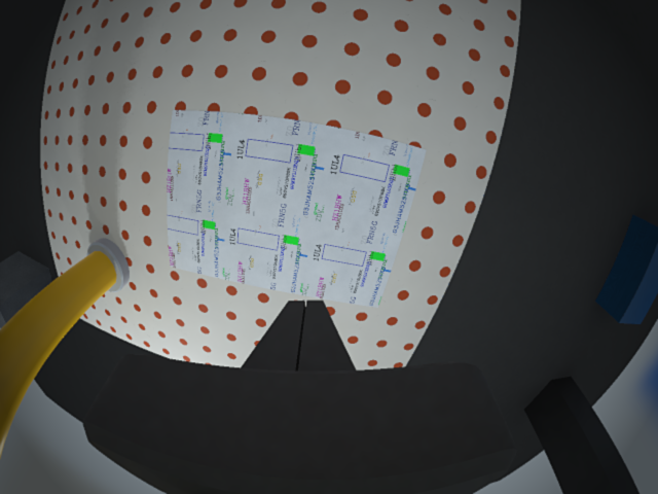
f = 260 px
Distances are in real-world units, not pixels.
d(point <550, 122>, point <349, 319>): 1171 millimetres.
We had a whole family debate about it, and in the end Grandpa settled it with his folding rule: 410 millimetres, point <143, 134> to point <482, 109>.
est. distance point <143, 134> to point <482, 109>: 410 millimetres.
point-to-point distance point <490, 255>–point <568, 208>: 510 millimetres.
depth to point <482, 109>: 240 millimetres.
